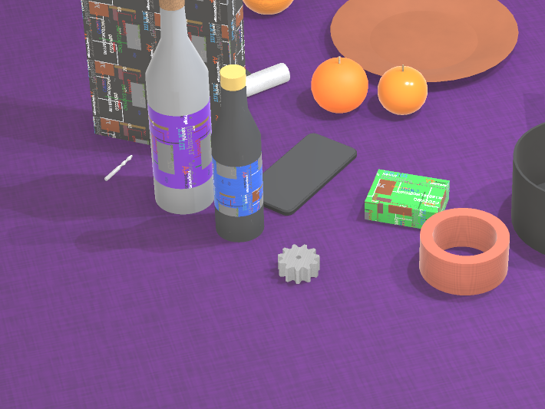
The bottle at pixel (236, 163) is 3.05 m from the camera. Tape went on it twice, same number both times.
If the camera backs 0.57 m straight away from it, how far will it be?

That would be 3.62 m.

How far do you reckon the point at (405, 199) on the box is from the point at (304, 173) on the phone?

It comes to 0.21 m.

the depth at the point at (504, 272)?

3.05 m.

